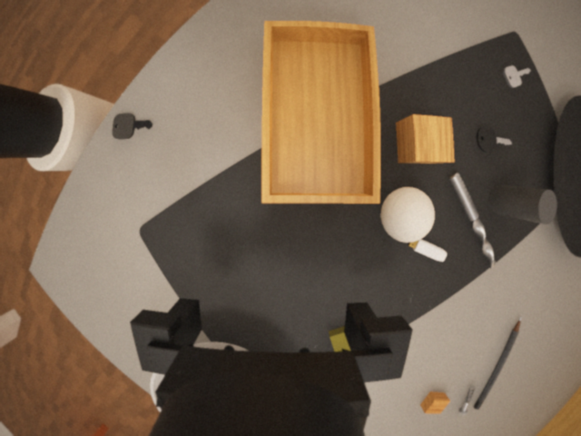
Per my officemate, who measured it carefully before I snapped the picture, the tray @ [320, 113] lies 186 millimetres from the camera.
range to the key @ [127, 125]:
186 millimetres
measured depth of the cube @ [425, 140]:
161 millimetres
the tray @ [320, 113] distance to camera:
186 millimetres
